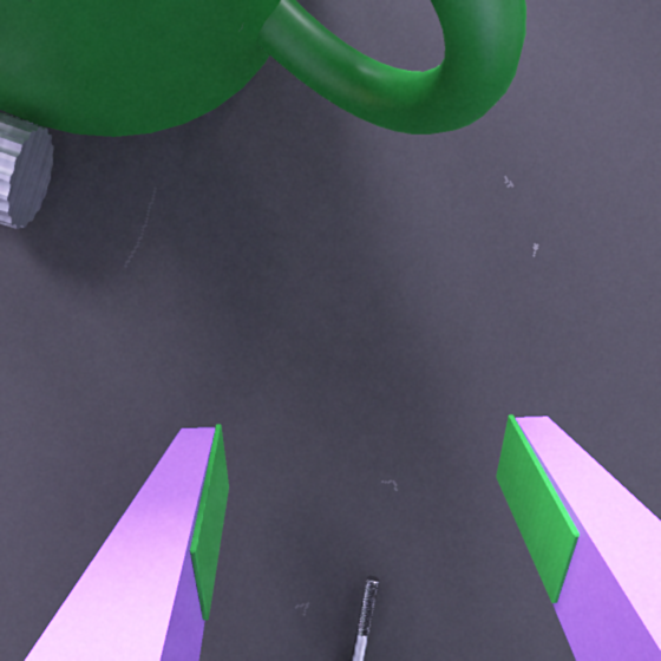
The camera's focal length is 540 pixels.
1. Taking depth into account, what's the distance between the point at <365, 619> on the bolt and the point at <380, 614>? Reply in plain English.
As the crow flies, the point at <365, 619> on the bolt to the point at <380, 614> is 7 millimeters.
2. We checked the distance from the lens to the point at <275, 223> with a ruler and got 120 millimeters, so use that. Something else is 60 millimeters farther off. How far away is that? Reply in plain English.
That comes to 180 millimeters.
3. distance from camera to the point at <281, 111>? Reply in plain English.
The camera is separated from the point at <281, 111> by 119 millimeters.
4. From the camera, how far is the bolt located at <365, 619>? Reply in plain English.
The distance from the camera to the bolt located at <365, 619> is 126 millimeters.
